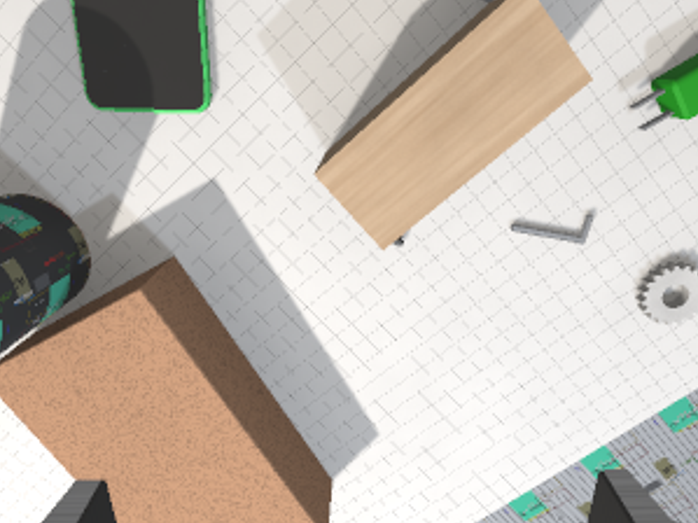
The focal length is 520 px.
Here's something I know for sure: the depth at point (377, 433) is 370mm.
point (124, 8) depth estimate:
273mm
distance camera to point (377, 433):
370mm
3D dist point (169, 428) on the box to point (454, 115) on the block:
240mm
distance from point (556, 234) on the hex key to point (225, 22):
225mm
